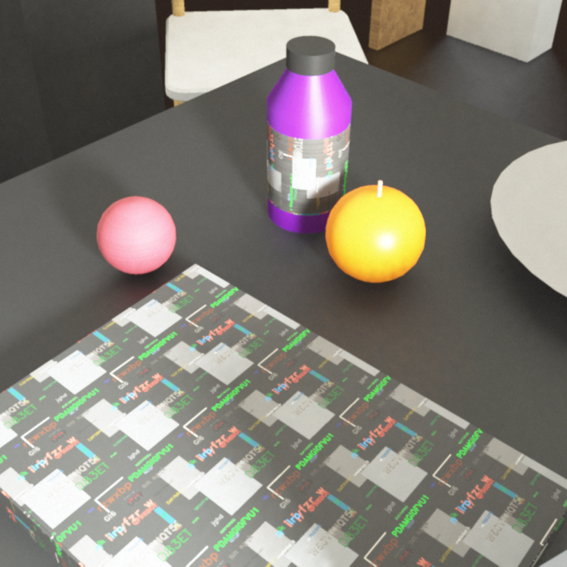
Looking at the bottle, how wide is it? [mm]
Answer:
52 millimeters
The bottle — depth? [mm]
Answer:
494 millimeters
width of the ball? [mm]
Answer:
46 millimeters
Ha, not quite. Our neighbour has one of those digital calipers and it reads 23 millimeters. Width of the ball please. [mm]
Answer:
23 millimeters
